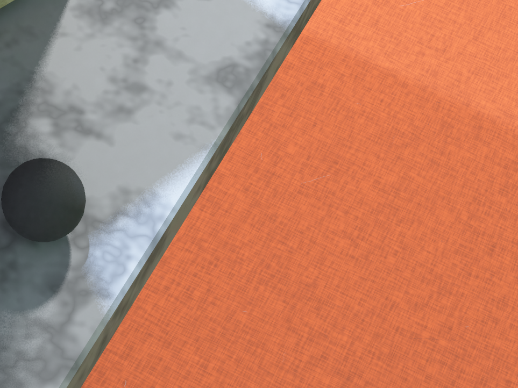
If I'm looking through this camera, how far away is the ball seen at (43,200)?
18.9 inches
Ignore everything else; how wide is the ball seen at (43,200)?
1.2 inches
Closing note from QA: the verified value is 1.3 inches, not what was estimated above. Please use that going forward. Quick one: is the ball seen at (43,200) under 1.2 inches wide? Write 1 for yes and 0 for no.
0
